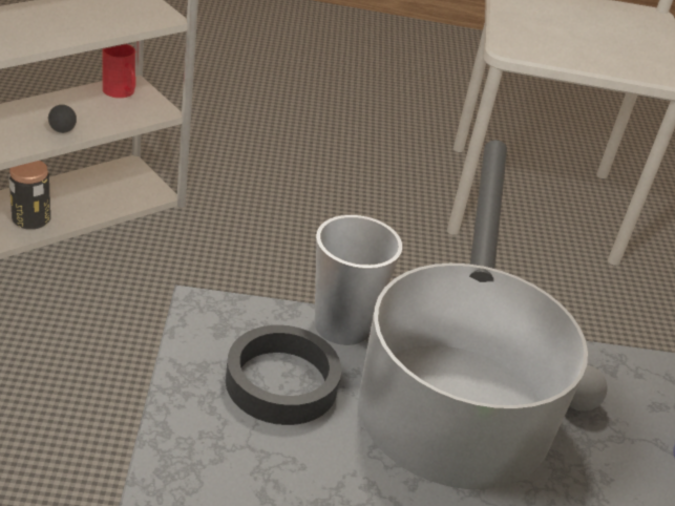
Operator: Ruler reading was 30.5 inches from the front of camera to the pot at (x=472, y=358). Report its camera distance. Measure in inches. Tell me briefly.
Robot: It's 30.5 inches.
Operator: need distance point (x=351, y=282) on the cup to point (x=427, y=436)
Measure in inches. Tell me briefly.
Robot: I get 5 inches.
